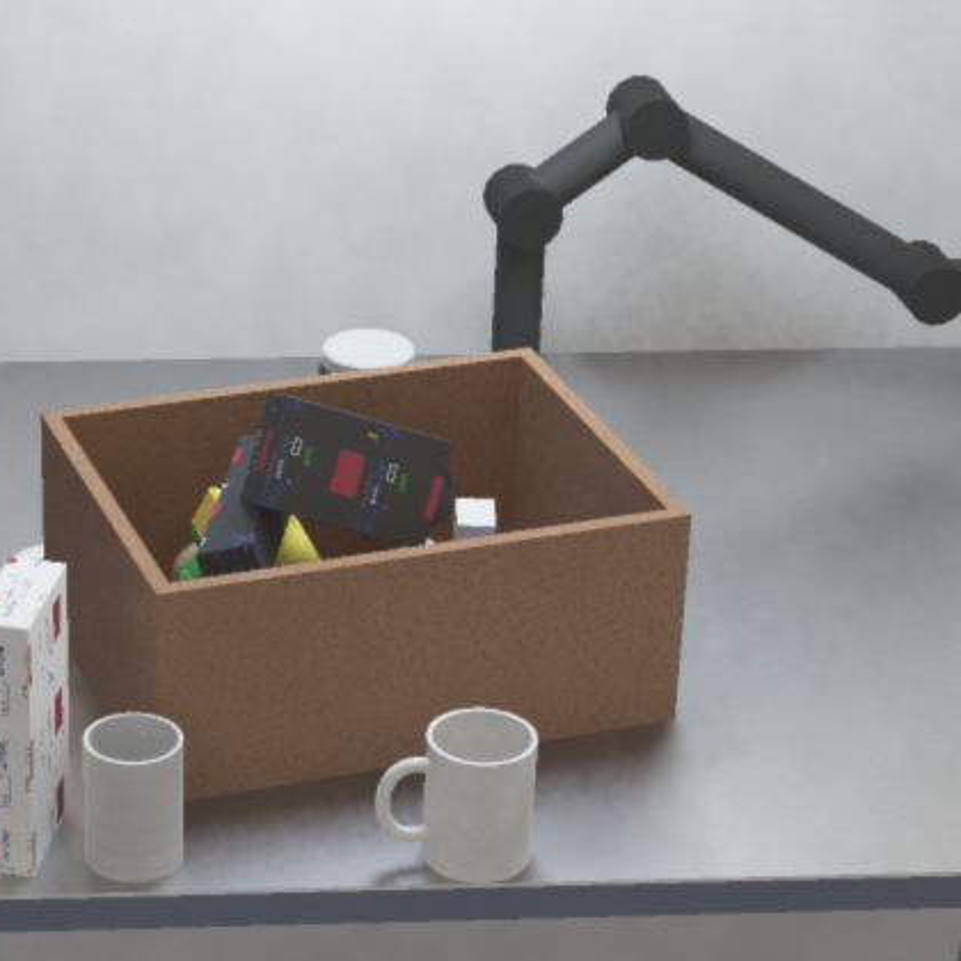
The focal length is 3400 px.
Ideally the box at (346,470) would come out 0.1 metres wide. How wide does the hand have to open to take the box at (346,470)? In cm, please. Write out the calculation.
Distance: about 243.2 cm
Edges: (331, 525), (361, 417)
Span in the image = sqrt((361 - 331)^2 + (525 - 417)^2) = 112 px
Actual span = distance * span in the image / focal length = 243.2 * 112 / 3400 = 8.0 cm
